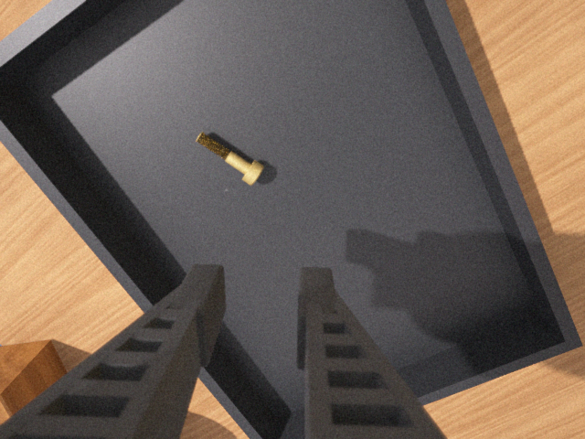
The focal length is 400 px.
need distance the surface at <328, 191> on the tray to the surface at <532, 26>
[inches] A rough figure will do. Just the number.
4
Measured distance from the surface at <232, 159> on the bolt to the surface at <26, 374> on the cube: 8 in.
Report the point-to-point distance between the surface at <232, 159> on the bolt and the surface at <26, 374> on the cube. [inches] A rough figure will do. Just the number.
8
